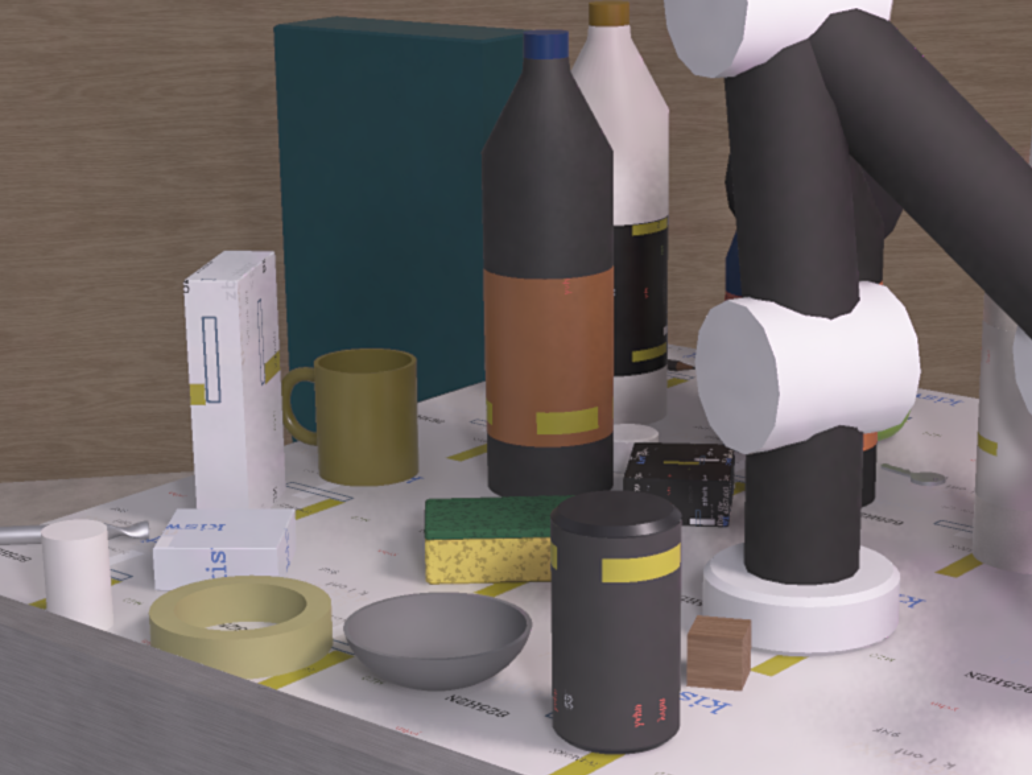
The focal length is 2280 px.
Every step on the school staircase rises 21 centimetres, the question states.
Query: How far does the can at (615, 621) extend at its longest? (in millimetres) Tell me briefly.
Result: It comes to about 133mm.
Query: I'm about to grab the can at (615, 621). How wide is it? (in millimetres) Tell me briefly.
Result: 64mm, roughly.
